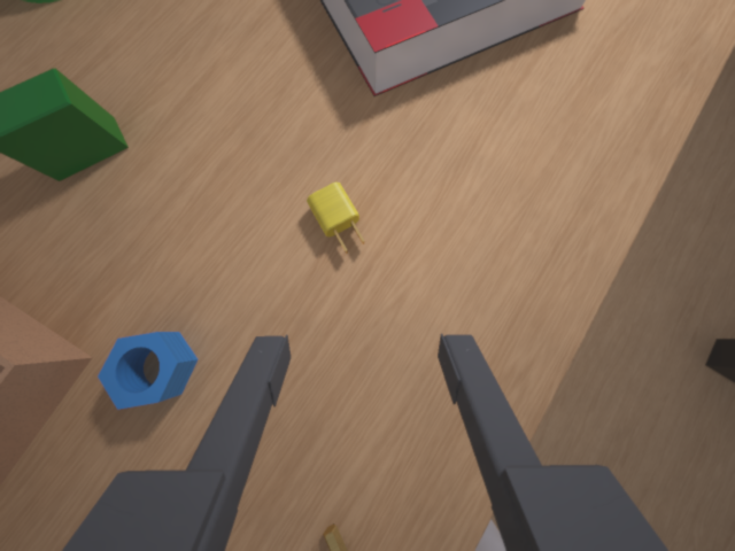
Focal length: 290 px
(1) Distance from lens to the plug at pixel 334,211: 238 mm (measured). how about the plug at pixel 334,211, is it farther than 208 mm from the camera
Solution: yes
